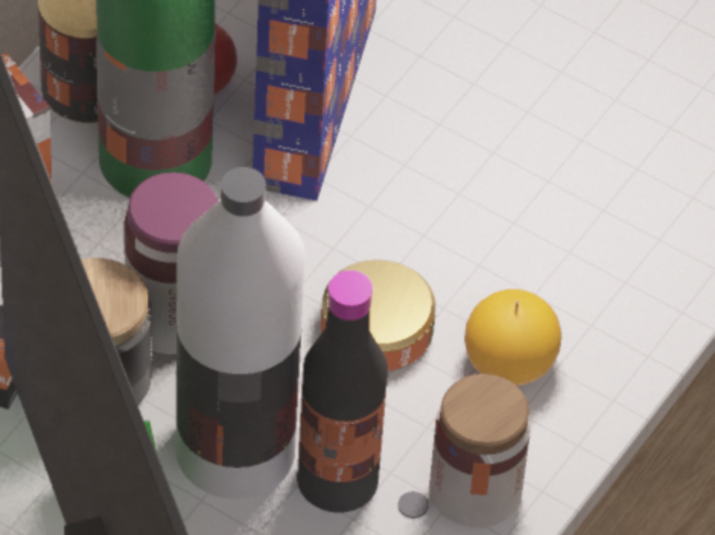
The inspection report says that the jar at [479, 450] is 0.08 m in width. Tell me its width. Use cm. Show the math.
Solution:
Real span ≈ 8.0 cm (from the question)
There's nothing to calculate: the width is 8.0 cm.
